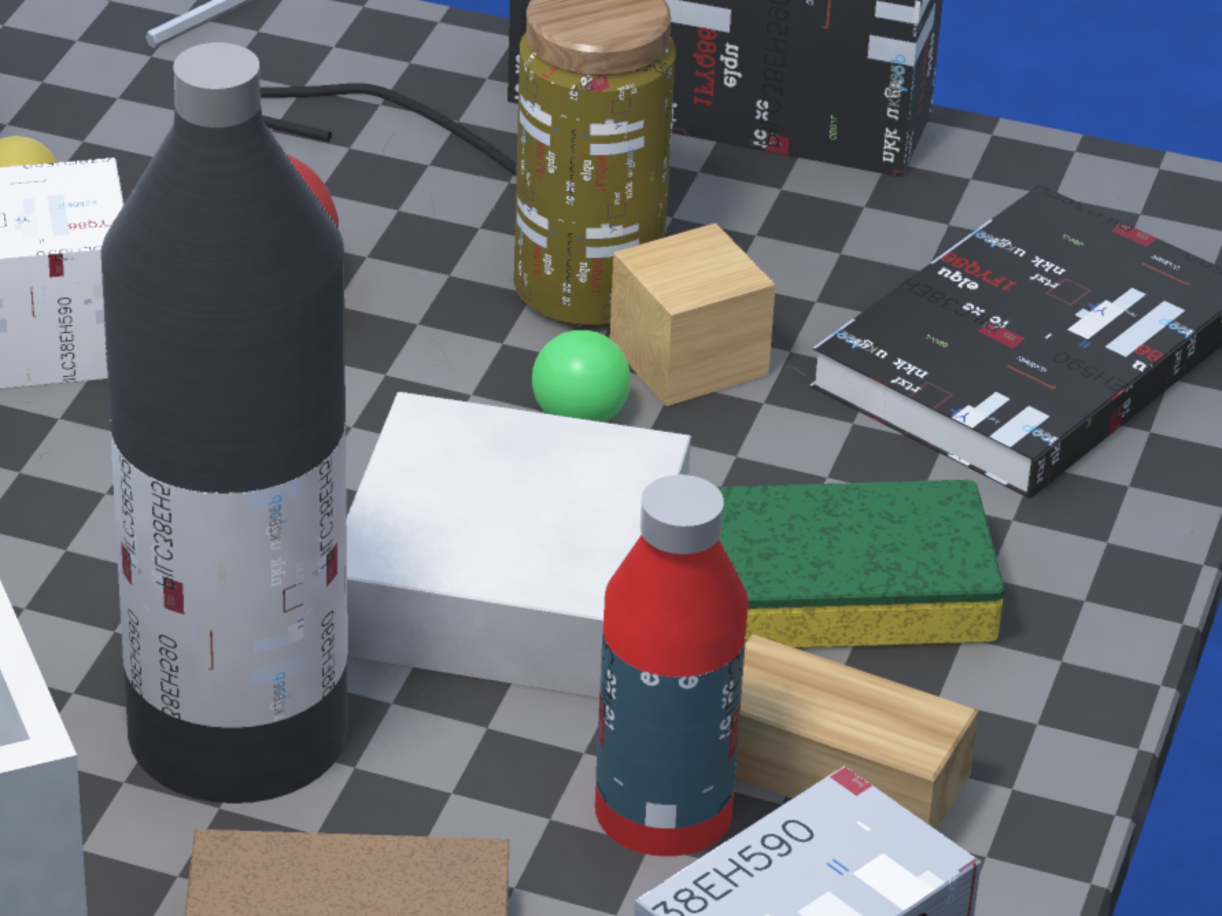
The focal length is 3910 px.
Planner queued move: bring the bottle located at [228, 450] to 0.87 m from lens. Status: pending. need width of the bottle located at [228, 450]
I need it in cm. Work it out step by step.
Depth ≈ 144.0 cm
Endpoints: (109, 424), (344, 421)
Size in pixels = √((344 - 109)² + (424 - 421)²) = 235 px
Actual size = depth × size in pixels / focal length = 144.0 × 235 / 3910 = 8.7 cm
